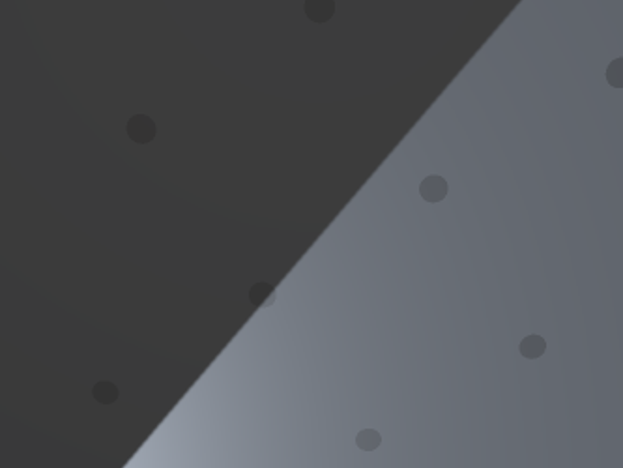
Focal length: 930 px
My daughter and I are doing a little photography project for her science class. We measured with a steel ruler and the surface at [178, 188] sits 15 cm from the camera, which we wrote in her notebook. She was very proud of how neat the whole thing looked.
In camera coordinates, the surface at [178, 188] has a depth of 15 cm.
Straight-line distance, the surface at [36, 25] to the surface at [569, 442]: 11 cm.
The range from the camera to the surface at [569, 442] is 16 cm.
